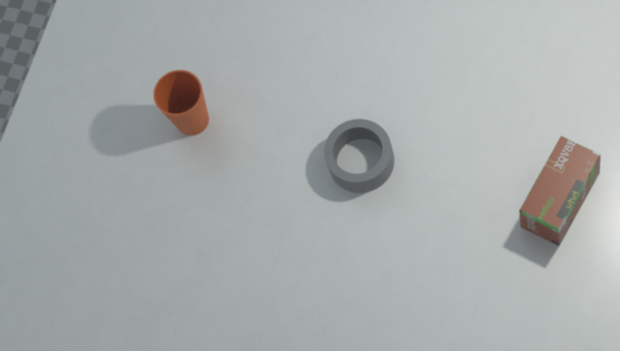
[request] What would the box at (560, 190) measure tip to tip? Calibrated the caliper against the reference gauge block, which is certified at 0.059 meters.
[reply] 0.15 meters.
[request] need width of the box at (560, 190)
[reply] I'd say 0.08 meters.
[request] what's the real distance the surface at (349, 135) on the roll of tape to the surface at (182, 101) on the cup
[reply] Somewhere around 0.27 meters.
